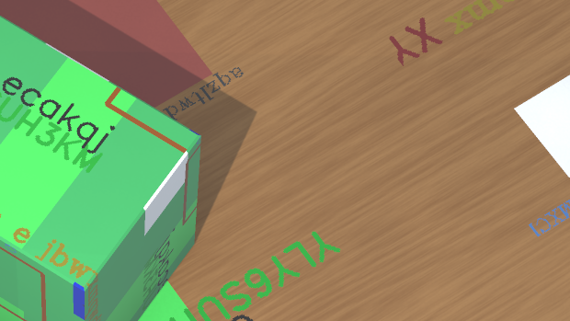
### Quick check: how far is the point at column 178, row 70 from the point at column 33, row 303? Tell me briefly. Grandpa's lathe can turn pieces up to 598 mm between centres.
Just about 127 mm.

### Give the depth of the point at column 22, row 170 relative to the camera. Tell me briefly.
I'd say 1037 mm.

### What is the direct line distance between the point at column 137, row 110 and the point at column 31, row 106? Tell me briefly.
33 mm or so.

